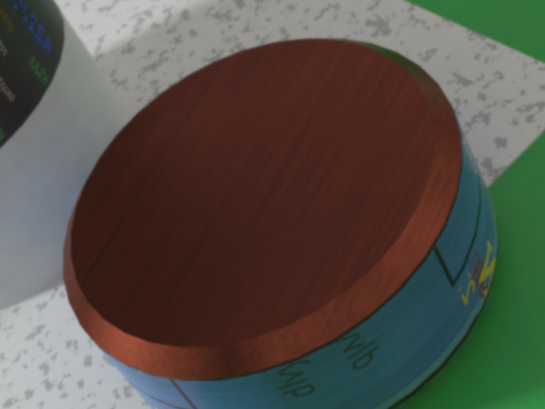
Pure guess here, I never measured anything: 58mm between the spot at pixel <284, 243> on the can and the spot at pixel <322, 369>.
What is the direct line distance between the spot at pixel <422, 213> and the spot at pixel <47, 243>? Around 105mm
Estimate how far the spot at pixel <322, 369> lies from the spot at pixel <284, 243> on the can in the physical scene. Around 25mm
